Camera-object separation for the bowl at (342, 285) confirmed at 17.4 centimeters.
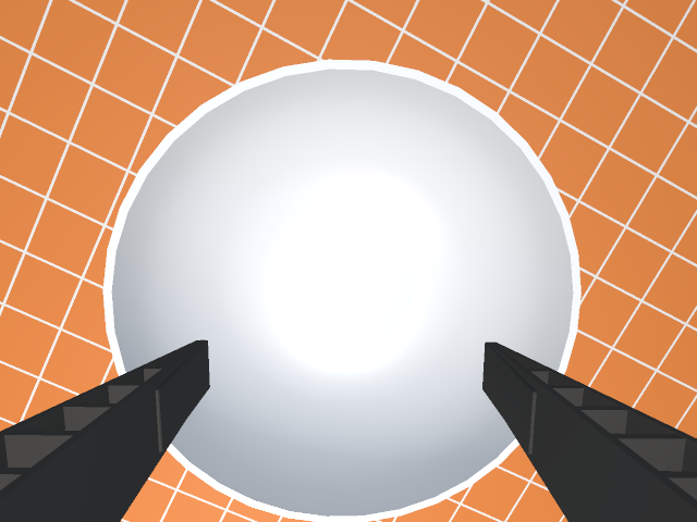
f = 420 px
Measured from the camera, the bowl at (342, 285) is 17.4 centimeters away.
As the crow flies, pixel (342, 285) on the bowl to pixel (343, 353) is 3 centimeters.
